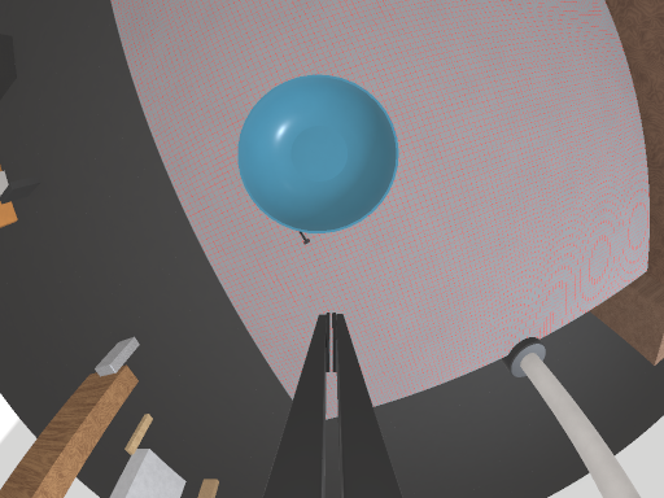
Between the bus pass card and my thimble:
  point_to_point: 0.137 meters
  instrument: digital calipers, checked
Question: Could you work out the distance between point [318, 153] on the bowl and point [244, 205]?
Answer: Looks like 0.128 meters.

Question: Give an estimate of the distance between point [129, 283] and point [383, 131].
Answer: Around 1.526 meters, point to point.

